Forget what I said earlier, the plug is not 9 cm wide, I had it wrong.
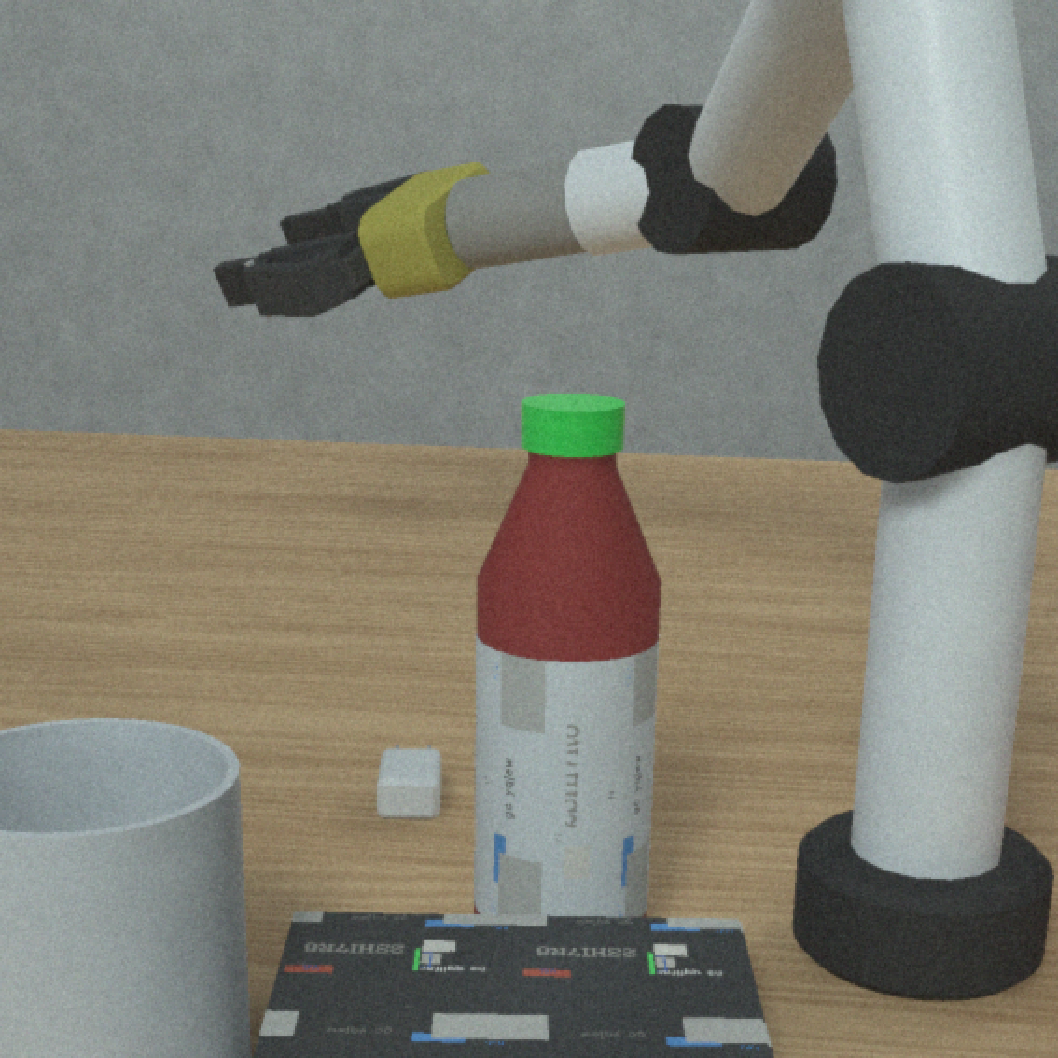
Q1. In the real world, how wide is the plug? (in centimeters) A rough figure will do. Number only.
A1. 2

